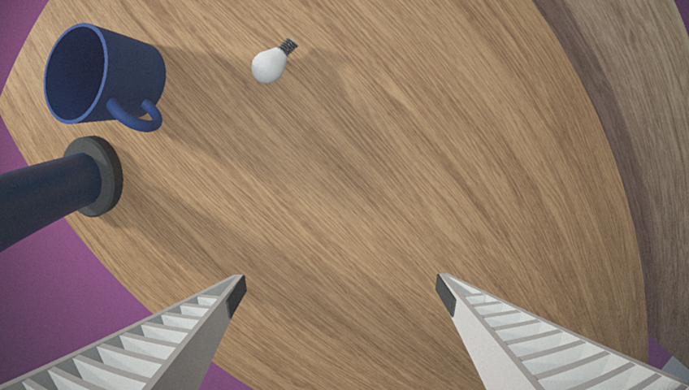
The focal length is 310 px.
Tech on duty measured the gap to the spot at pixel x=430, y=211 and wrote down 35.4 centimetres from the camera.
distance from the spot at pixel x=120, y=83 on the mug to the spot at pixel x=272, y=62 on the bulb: 14.7 centimetres
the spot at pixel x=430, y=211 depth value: 35.4 centimetres
